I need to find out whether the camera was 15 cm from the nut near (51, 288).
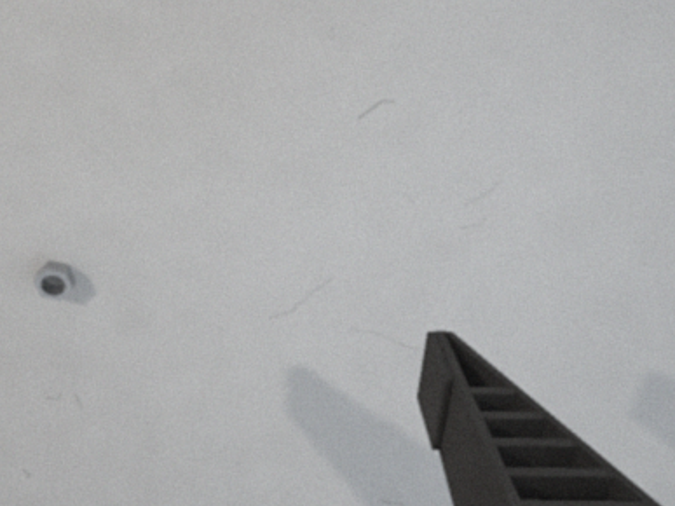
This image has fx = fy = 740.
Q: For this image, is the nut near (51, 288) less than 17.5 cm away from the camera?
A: no
